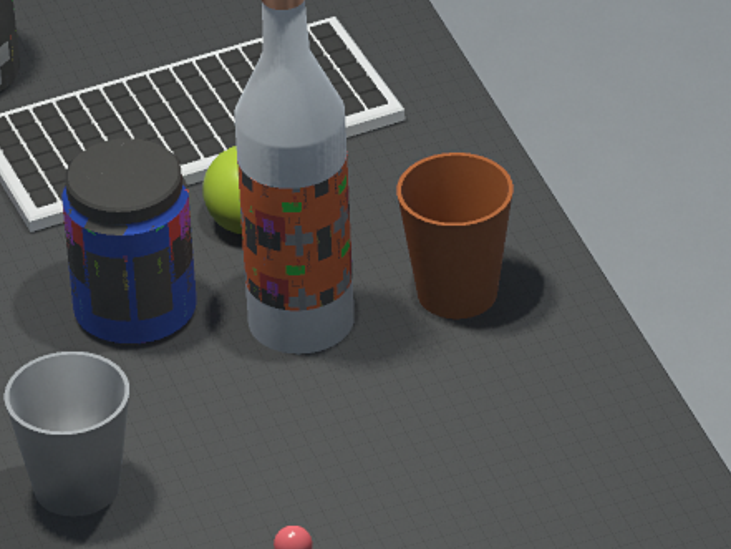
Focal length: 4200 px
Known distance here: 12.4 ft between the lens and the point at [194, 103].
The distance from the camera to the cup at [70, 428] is 11.2 ft.
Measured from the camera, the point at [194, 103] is 12.4 ft away.
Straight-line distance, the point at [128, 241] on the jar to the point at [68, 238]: 0.2 ft.
